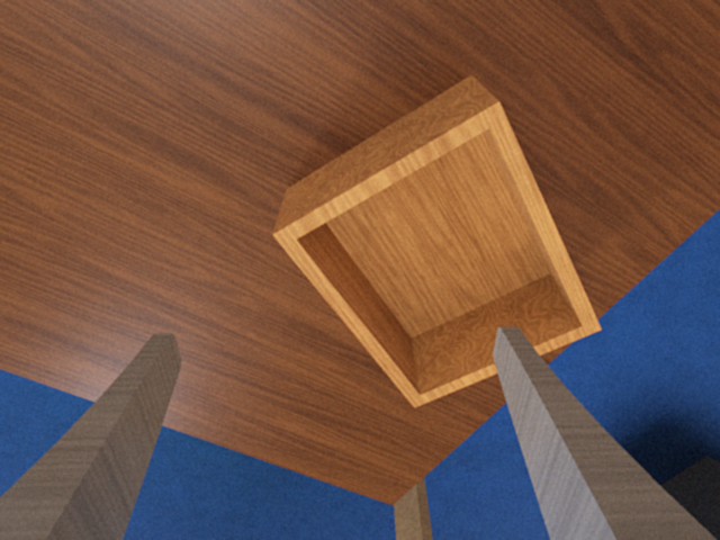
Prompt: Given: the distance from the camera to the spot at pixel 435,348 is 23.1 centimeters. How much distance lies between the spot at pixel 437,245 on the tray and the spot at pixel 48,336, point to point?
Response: roughly 20.4 centimeters

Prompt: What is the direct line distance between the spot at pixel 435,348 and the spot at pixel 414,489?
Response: roughly 122.9 centimeters

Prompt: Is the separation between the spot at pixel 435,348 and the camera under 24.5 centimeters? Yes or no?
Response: yes

